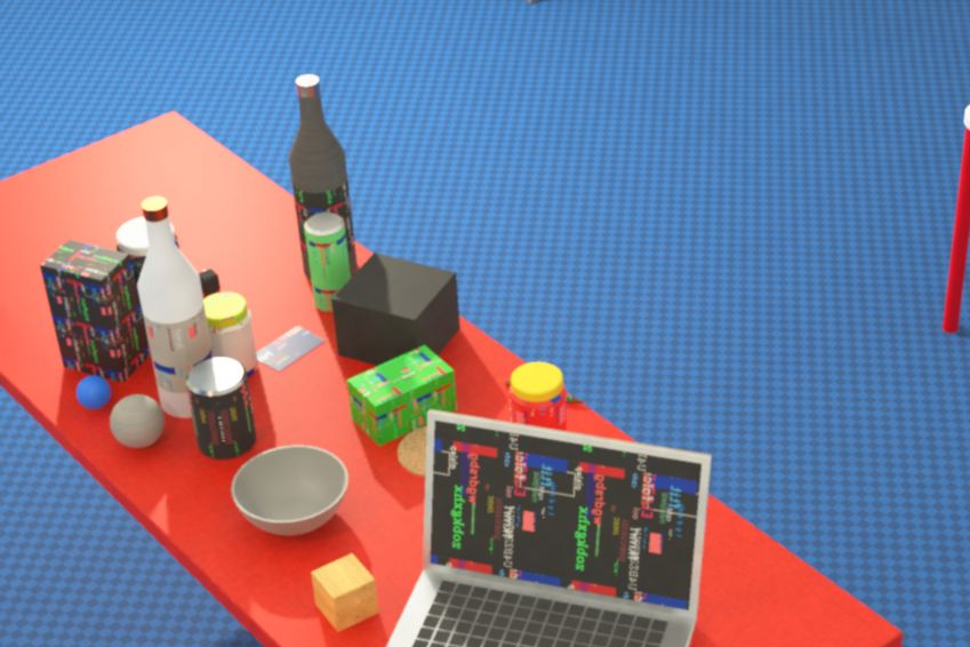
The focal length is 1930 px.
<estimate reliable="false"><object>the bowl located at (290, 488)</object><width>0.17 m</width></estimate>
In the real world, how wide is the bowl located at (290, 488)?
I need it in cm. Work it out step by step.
Depth ≈ 229.3 cm
Edge pixels: (232, 497), (346, 484)
Size in the image = sqrt((346 - 232)^2 + (497 - 484)^2) = 115 px
Physical size = depth * size in the image / focal length = 229.3 * 115 / 1930 = 13.7 cm
